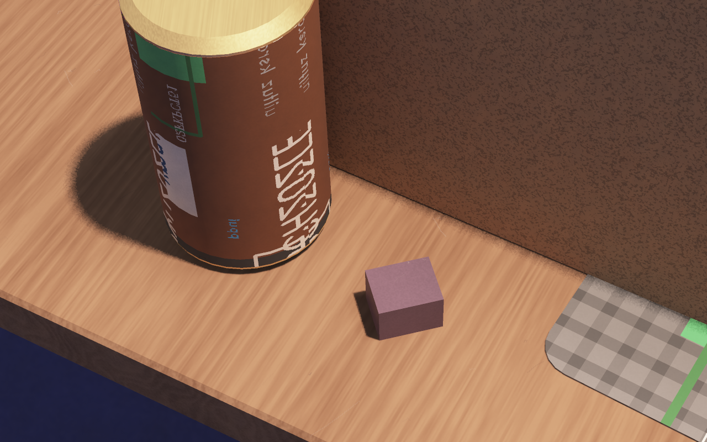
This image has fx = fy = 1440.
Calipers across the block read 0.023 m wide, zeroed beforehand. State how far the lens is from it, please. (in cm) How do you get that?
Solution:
True size = 2.3 cm (given)
Opposite edges: (369, 306), (440, 290)
Size in the image = sqrt((440 - 369)^2 + (306 - 290)^2) = 73 px
Depth = focal length * true size / size in the image = 1440 * 2.3 / 73 = 45.4 cm
